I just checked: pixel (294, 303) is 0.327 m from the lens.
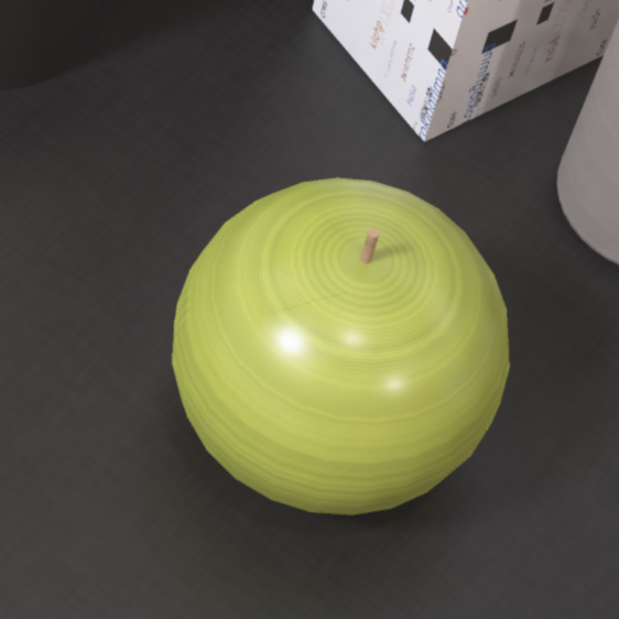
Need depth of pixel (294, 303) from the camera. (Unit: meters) 0.327 m.
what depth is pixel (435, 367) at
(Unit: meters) 0.329 m.
